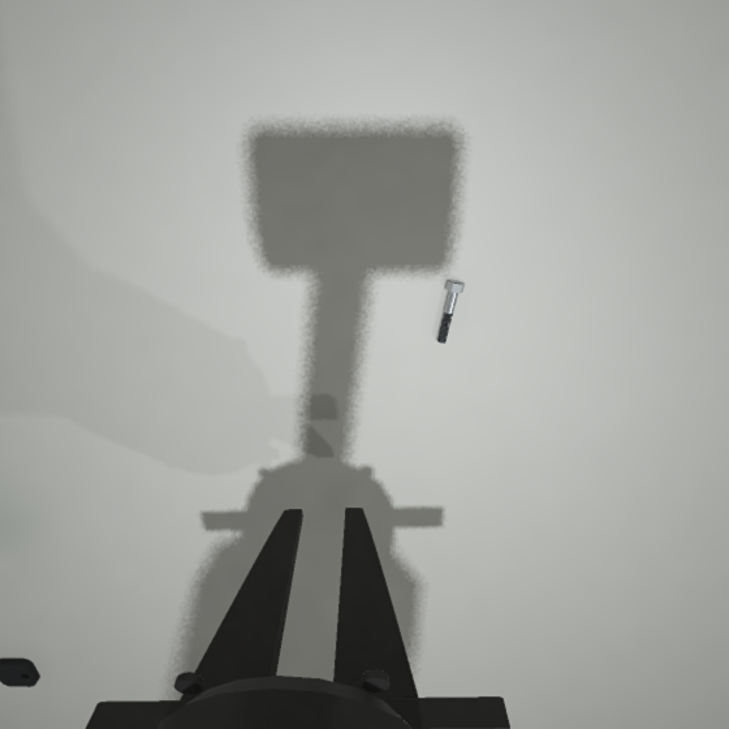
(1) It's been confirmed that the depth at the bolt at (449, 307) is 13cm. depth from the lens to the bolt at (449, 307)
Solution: 13cm
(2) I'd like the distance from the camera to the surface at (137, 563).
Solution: approximately 18.4cm
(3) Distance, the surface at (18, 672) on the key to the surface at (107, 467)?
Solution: approximately 15cm
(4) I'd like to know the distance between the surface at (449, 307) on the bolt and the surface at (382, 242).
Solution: approximately 2.9cm
